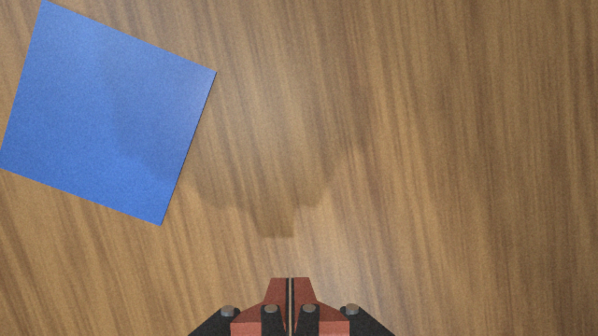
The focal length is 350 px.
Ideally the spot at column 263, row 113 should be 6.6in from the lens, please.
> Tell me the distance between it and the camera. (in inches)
Around 6.7in.
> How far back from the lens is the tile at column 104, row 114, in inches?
Around 6.5in.
